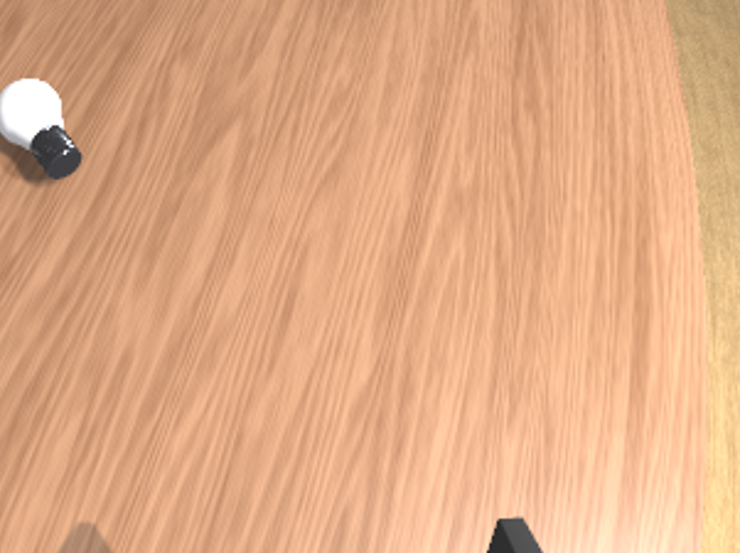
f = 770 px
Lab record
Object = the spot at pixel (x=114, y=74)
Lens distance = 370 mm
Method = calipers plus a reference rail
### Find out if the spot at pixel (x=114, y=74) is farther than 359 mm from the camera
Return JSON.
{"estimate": true}

